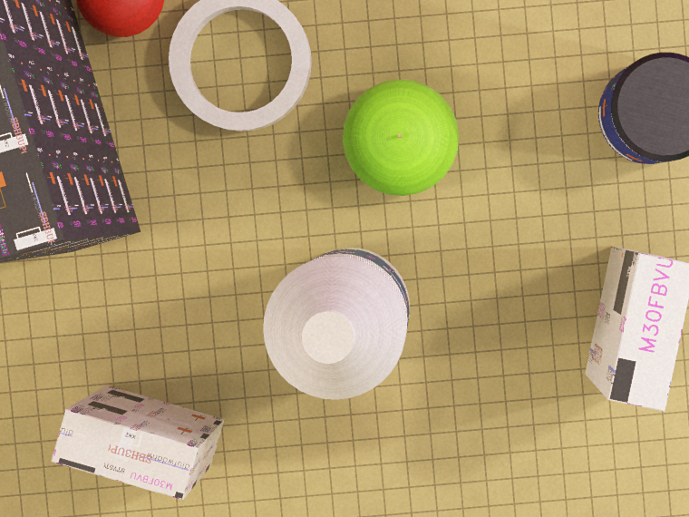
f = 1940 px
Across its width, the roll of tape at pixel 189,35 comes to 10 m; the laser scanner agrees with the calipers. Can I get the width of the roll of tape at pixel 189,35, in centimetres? I think there's been a mix-up: it looks like 10.2 centimetres, not 10 m.
